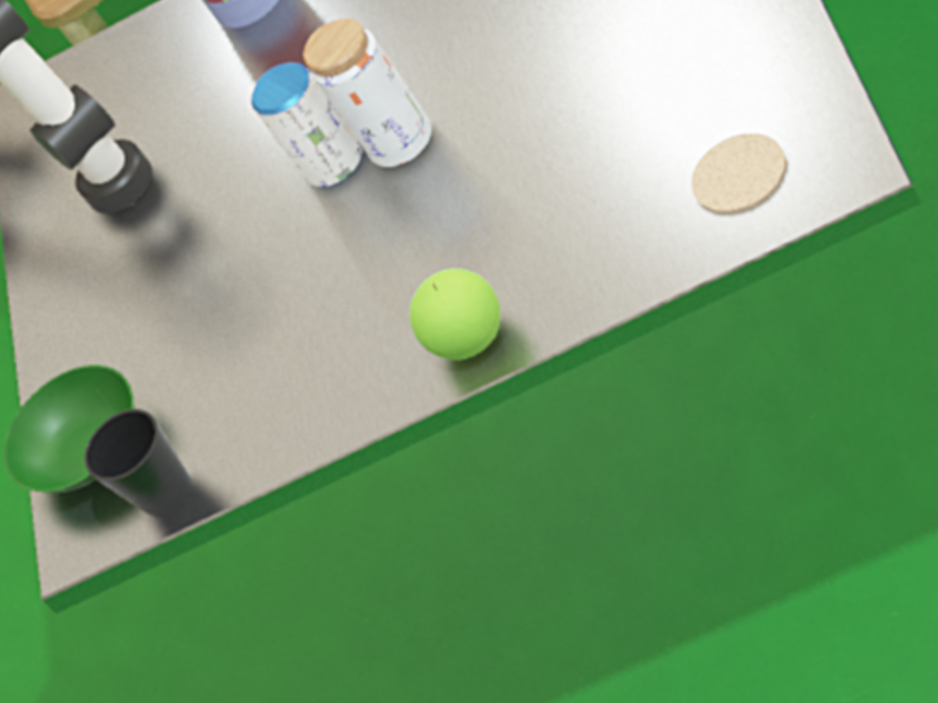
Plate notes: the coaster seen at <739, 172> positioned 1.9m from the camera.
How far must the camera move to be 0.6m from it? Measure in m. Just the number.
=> 1.3
